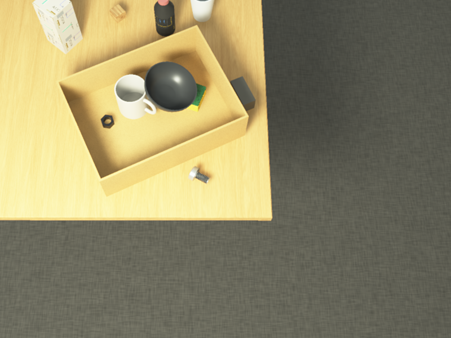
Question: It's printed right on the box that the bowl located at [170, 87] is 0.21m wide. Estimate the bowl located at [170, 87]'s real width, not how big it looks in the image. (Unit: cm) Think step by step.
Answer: Real size: about 21.0 cm (given)
No estimate is needed, so the answer is 21.0 cm.
